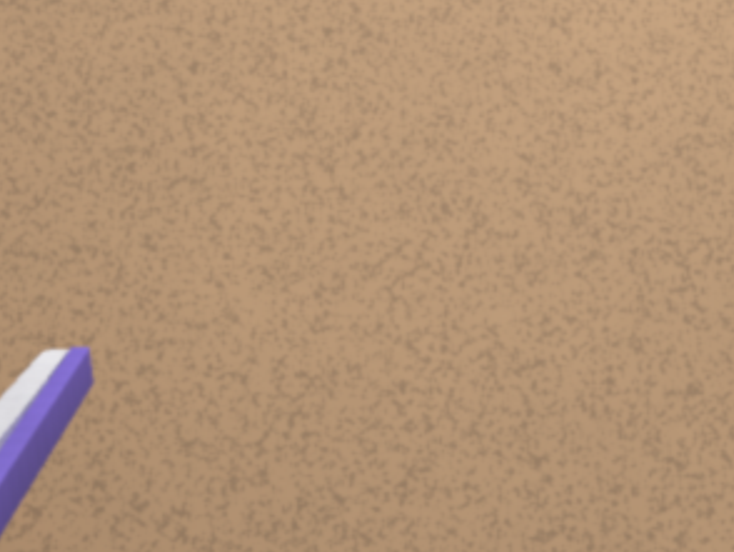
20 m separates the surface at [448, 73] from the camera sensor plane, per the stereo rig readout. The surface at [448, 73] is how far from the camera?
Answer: It looks closer to 19.6 cm, so I'd double-check that 20 m.
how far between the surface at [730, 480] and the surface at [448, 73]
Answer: 8.8 cm
